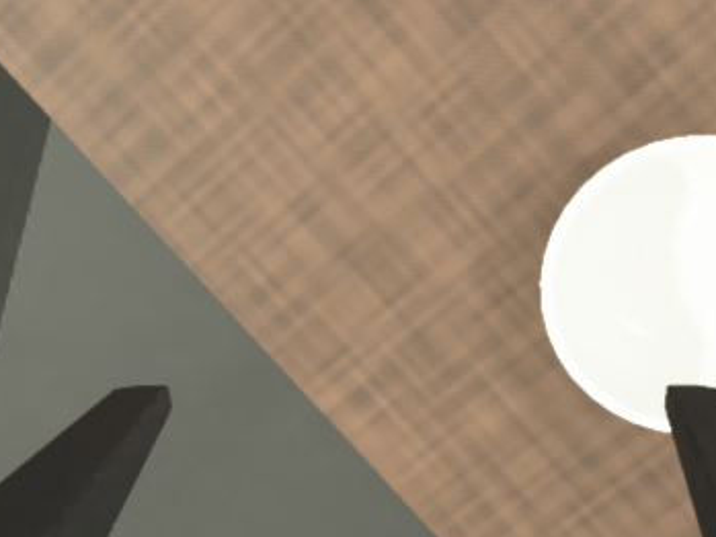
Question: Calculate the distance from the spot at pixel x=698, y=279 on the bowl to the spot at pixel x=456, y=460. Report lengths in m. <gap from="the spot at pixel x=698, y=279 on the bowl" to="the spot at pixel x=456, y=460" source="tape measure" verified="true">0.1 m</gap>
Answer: 0.1 m

